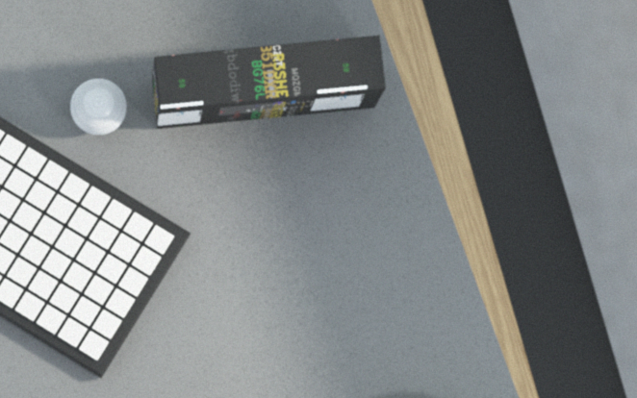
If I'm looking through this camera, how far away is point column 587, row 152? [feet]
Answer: 10ft.
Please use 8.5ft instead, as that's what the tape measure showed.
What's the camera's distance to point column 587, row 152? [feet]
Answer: 8.5ft.
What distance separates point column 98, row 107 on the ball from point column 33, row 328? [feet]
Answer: 0.5ft.
